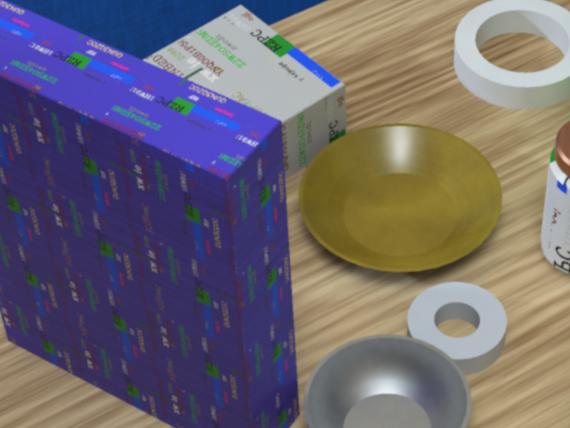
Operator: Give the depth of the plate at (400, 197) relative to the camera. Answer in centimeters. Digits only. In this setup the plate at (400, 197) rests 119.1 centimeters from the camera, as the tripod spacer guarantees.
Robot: 119.1
